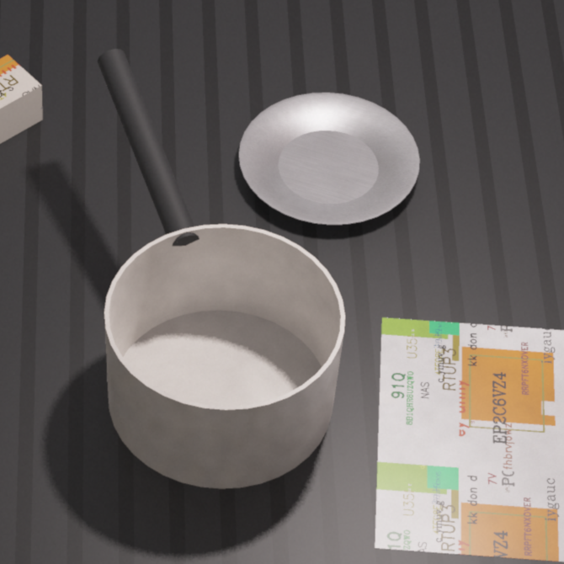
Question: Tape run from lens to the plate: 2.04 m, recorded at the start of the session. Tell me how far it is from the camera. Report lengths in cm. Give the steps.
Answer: Depth ≈ 204.0 cm (from the question)
There's nothing to calculate: the depth is 204.0 cm.
